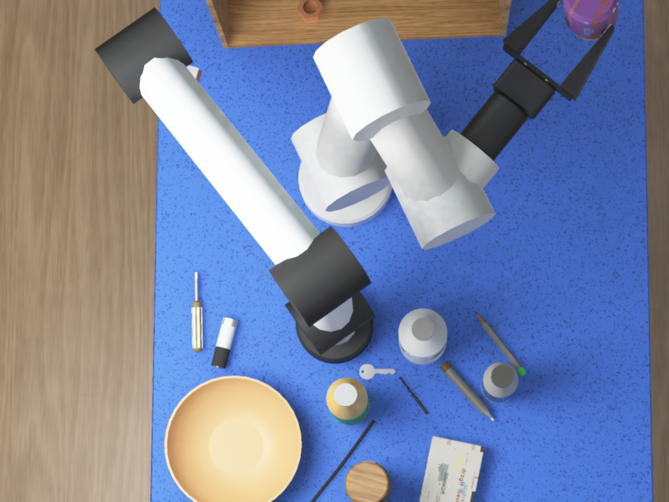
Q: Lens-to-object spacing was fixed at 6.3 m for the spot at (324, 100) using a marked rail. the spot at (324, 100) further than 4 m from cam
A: yes
